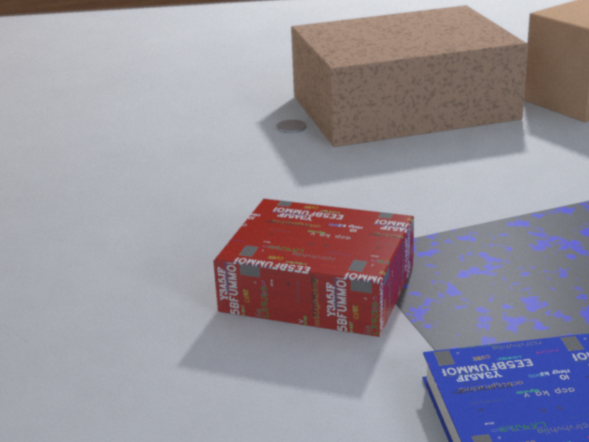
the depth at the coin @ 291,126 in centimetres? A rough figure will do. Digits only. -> 70
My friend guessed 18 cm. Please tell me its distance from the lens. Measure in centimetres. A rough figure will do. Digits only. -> 70
